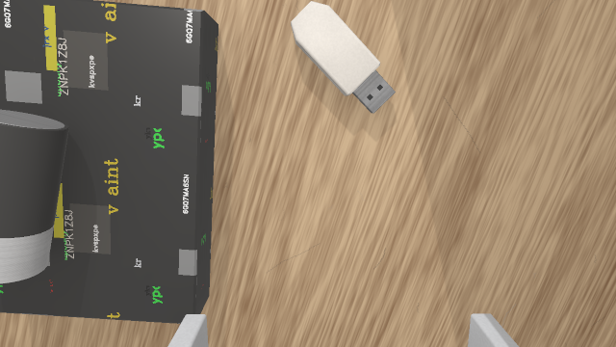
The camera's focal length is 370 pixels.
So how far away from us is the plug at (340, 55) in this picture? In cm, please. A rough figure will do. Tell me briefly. Looks like 14 cm.
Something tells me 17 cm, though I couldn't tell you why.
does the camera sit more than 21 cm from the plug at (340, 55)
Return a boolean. False
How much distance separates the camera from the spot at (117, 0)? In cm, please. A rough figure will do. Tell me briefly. The camera is 14 cm from the spot at (117, 0).
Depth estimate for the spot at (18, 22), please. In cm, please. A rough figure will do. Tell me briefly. About 12 cm from the camera.
